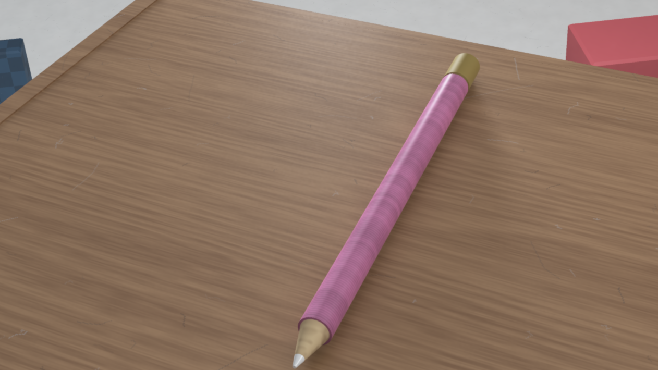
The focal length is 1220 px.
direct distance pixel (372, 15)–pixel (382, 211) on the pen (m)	3.104
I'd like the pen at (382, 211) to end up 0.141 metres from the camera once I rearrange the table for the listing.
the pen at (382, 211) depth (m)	0.288
